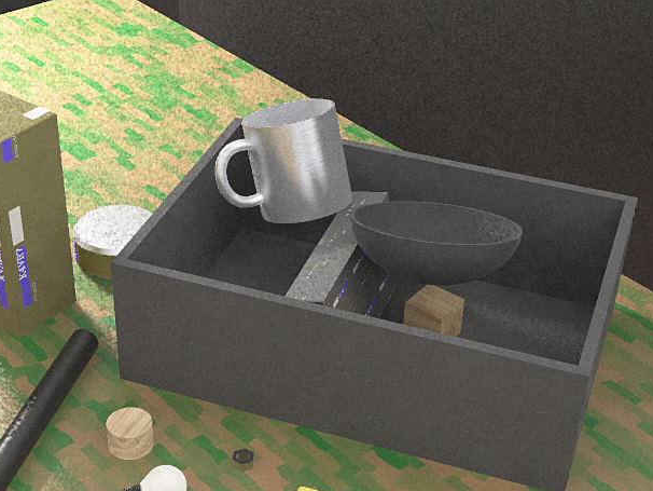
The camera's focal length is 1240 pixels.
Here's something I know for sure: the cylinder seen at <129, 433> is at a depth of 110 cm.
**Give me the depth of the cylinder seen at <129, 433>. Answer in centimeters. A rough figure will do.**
110

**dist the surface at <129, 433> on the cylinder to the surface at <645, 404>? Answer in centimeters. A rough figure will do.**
50

